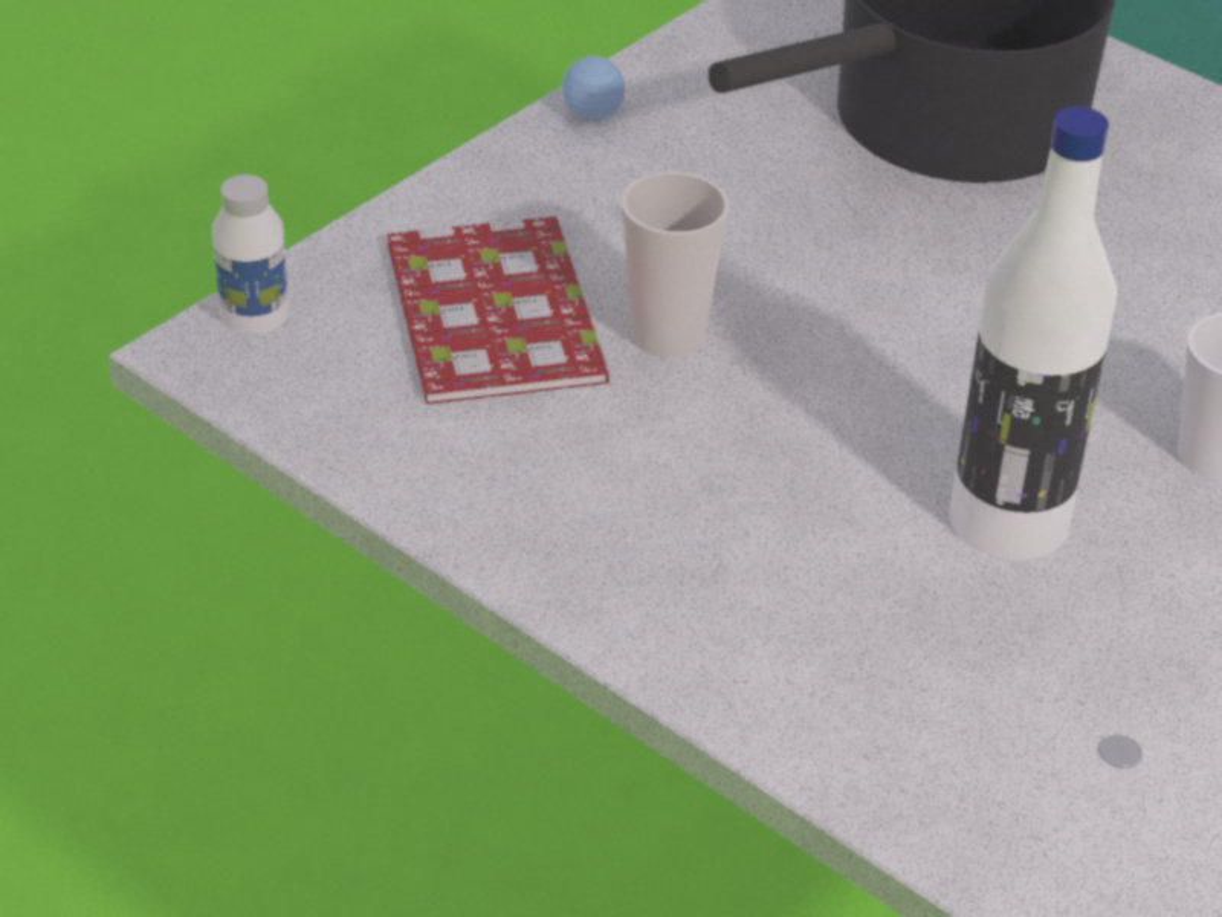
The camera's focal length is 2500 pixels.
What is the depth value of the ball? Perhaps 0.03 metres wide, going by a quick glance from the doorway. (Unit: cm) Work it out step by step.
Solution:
Physical size ~ 4.6 cm
Edge pixels: (562, 88), (623, 88)
Size in pixels = 623 - 562 = 61 px
Depth = focal length * physical size / size in pixels = 2500 * 4.6 / 61 = 188.5 cm
